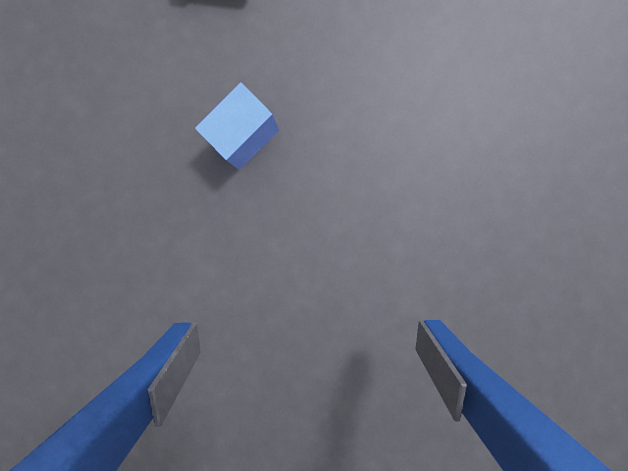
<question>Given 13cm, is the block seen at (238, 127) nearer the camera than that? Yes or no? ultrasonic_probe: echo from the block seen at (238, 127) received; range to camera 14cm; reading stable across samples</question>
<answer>No</answer>
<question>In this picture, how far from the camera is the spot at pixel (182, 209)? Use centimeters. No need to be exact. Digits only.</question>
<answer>16</answer>
